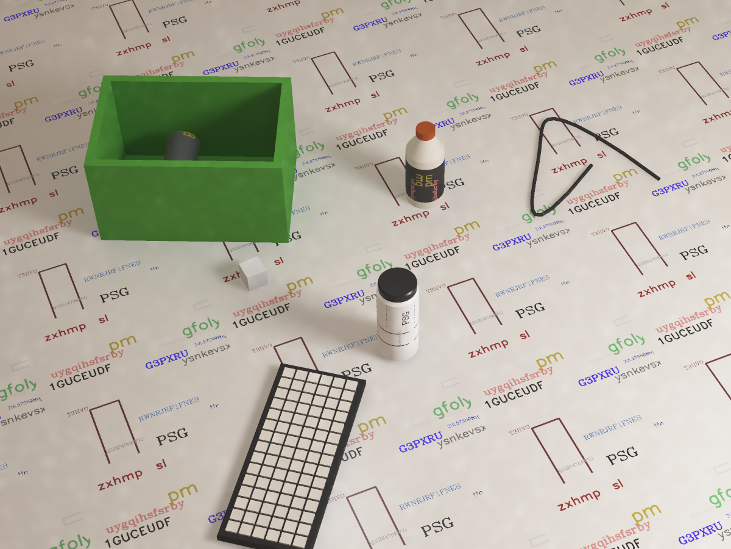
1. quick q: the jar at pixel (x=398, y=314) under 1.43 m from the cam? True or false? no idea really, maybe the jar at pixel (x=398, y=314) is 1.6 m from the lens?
false
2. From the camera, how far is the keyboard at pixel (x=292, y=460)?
The keyboard at pixel (x=292, y=460) sits about 2.12 m away.
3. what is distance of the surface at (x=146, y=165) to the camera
Depth: 2.29 m.
